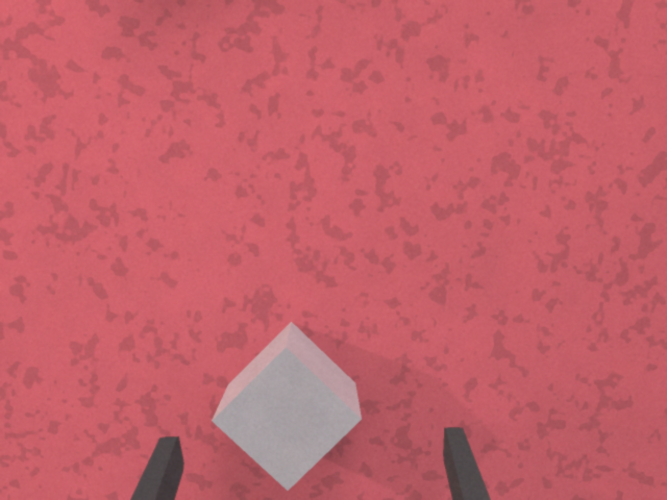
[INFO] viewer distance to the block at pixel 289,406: 19.9 centimetres
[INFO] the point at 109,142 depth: 22.4 centimetres
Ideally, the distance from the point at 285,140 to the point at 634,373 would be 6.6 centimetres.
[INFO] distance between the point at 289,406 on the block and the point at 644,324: 14.8 centimetres
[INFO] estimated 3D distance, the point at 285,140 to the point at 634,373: 17 centimetres
